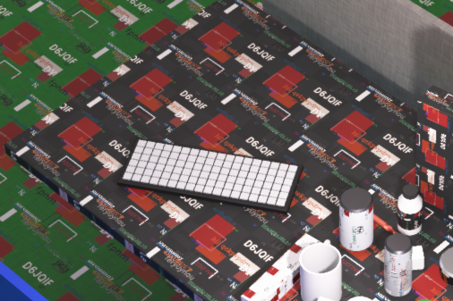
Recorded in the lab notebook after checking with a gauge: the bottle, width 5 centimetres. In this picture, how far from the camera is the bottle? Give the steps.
Physical size = 5.0 cm, as given
Edges: (397, 209), (421, 209)
Size in the image = 421 - 397 = 24 px
Focal length ~ 1880 px
Distance = focal length * physical size / size in the image = 1880 * 5.0 / 24 = 391.7 cm
